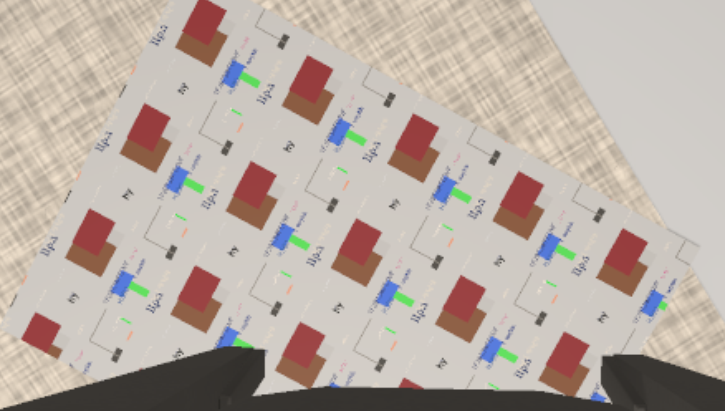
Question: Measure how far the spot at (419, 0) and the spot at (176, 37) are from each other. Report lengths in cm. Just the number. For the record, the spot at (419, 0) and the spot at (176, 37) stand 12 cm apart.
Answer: 12

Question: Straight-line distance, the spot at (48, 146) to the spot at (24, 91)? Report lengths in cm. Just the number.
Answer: 2.9

